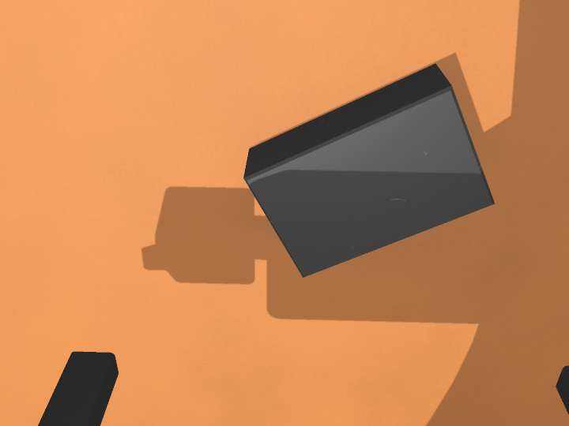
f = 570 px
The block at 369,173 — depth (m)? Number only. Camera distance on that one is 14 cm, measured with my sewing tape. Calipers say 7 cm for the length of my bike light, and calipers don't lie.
0.14

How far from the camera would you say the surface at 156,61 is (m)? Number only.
0.147

